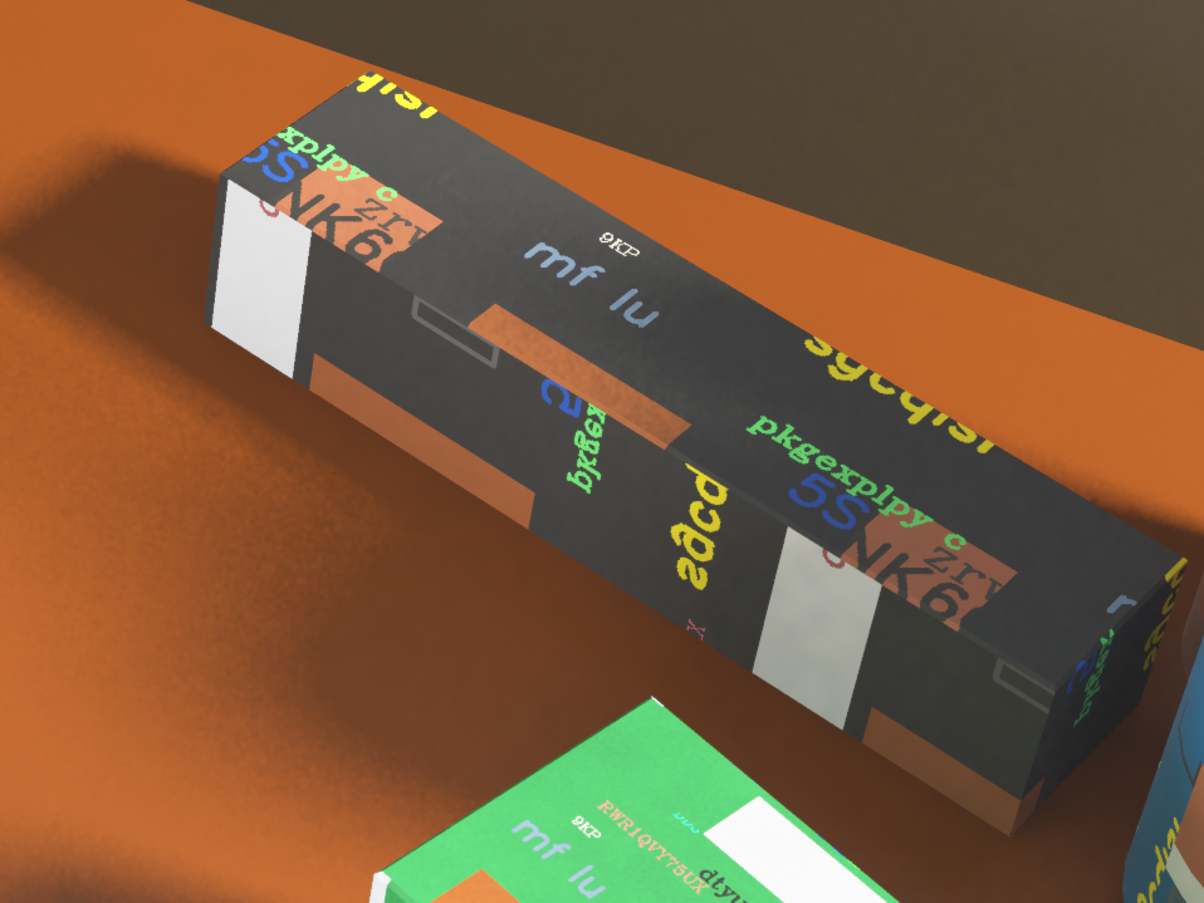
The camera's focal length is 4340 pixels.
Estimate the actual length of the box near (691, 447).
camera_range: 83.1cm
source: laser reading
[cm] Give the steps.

Depth = 83.1 cm, as given
Edges: (245, 155), (1126, 716)
Size in pixels = sqrt((1126 - 245)^2 + (716 - 155)^2) = 1044 px
Real size = depth * size in pixels / focal length = 83.1 * 1044 / 4340 = 20.0 cm
